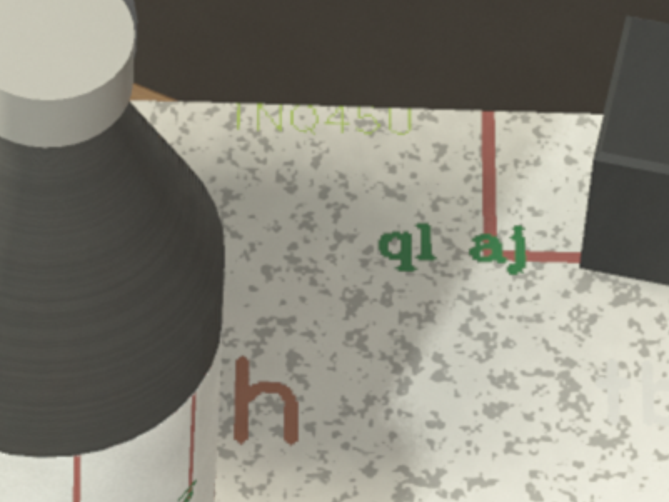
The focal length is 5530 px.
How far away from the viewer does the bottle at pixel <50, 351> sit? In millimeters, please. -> Approx. 980 mm.
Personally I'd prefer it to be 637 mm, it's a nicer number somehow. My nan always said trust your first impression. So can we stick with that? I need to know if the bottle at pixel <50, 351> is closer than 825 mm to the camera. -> No.
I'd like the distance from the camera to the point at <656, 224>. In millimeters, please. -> Approx. 1163 mm.
